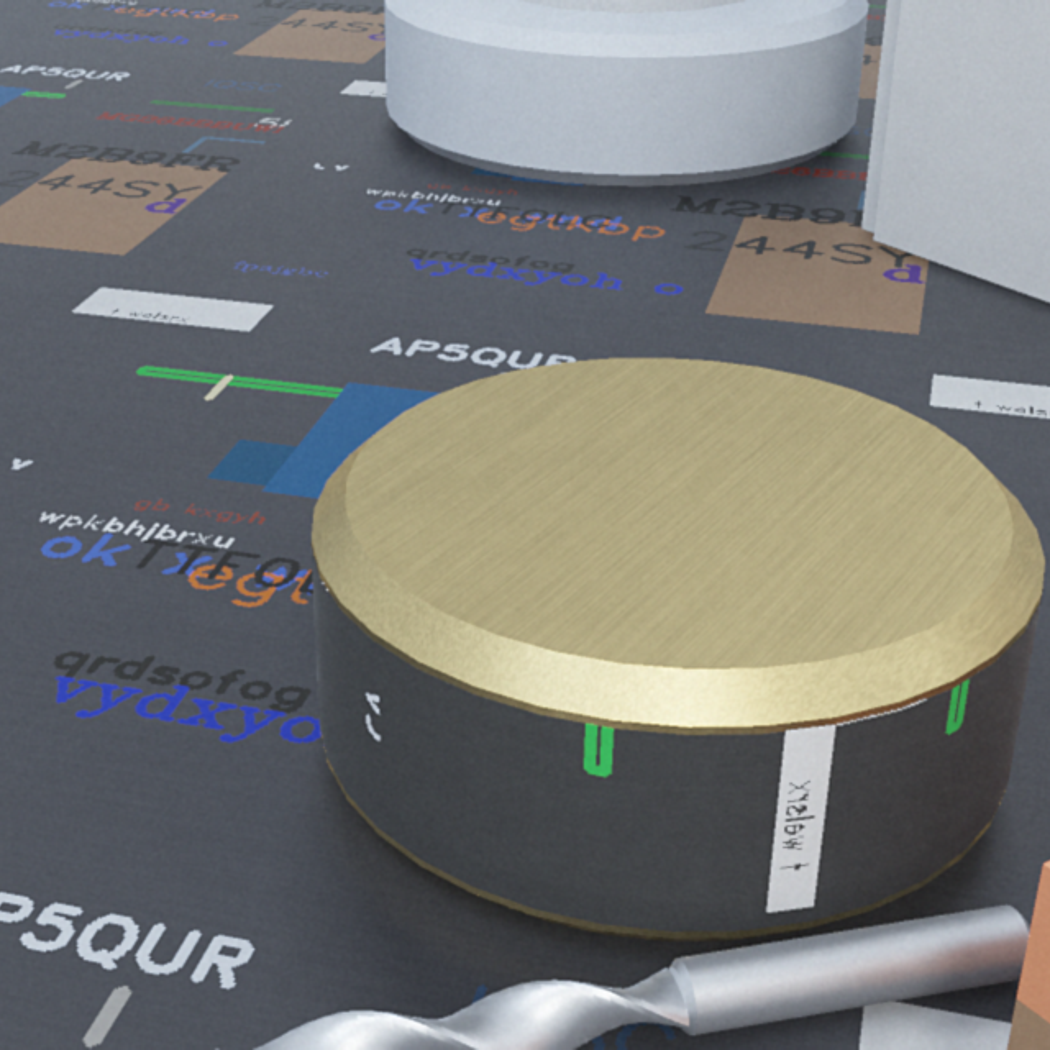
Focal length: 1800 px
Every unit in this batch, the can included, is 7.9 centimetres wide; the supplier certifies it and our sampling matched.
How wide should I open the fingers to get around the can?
7.9 centimetres

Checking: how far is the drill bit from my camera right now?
17.9 centimetres

